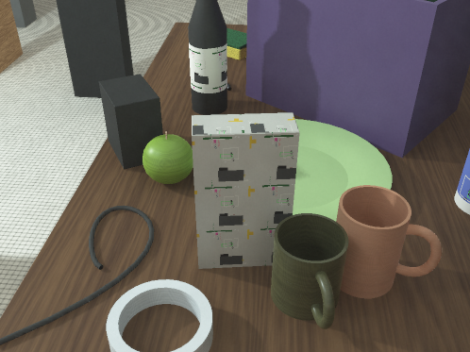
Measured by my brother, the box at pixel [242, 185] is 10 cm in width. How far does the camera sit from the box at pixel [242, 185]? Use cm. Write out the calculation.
True span: about 10.0 cm, as given
Edges: (194, 192), (293, 188)
Apparent span = sqrt((293 - 194)^2 + (192 - 188)^2) = 99 px
Focal length: about 510 px
Depth = focal length * true span / apparent span = 510 * 10.0 / 99 = 51.5 cm
